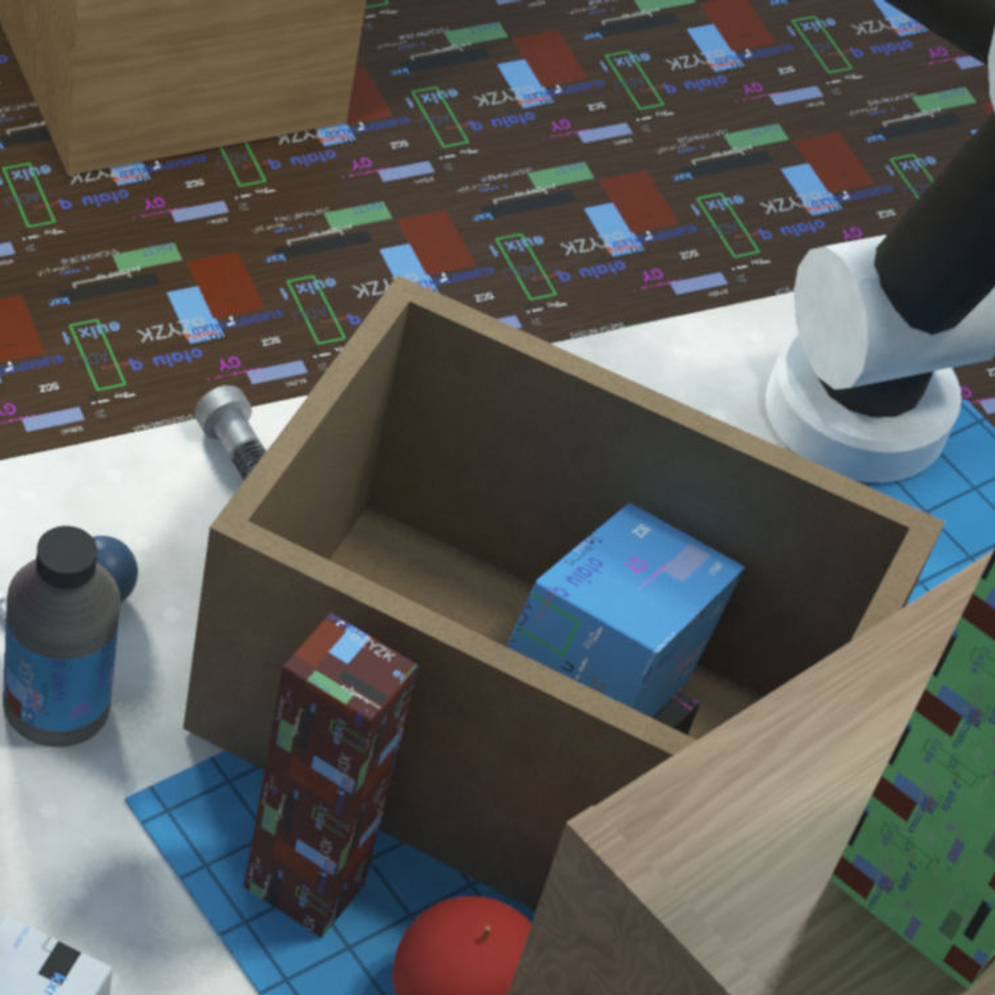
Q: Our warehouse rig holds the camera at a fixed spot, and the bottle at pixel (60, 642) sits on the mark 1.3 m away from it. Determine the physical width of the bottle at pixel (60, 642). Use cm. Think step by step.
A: Distance ≈ 130.0 cm (given)
Opposite edges: (5, 632), (115, 640)
Apparent size = √((115 − 5)² + (640 − 632)²) = 110 px
Focal length ≈ 2700 px
Physical size = distance × apparent size ÷ focal length = 130.0 × 110 ÷ 2700 = 5.3 cm
